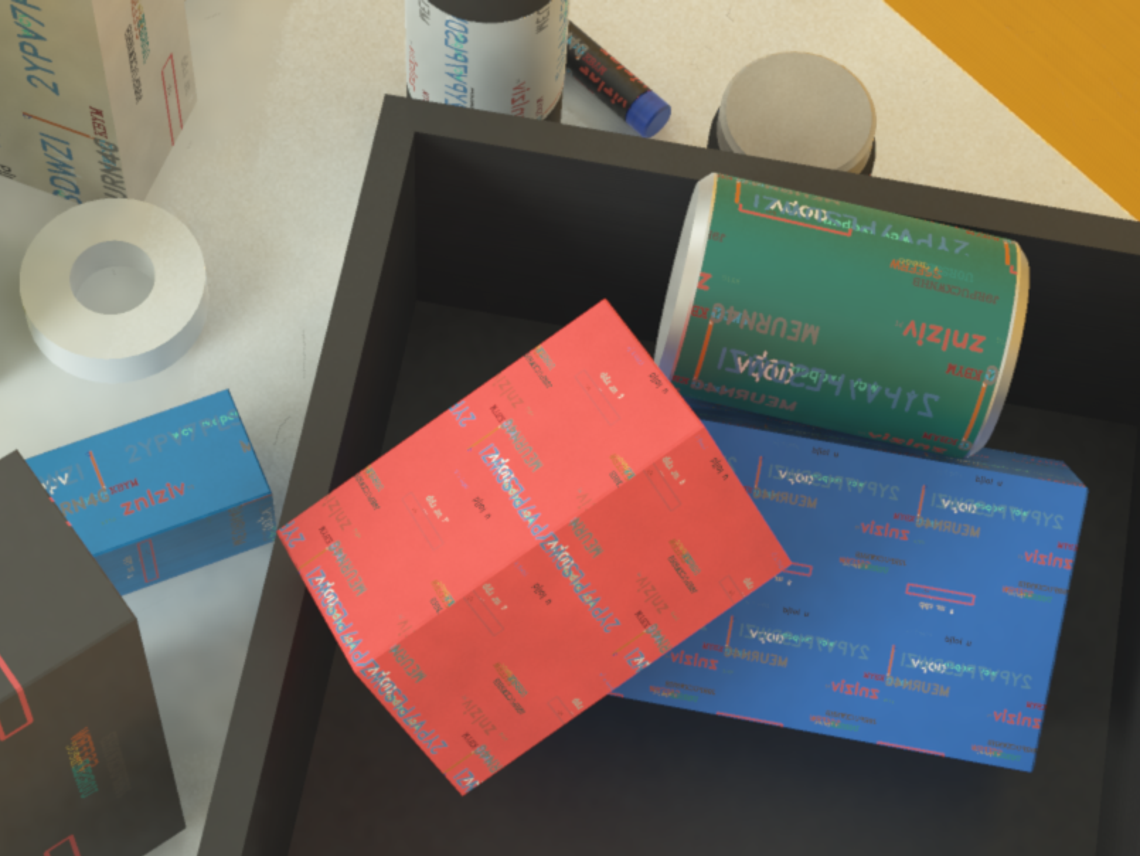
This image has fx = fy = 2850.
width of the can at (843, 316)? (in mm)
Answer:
72 mm
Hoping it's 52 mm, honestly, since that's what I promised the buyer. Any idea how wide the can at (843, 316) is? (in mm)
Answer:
72 mm
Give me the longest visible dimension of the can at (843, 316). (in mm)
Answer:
112 mm
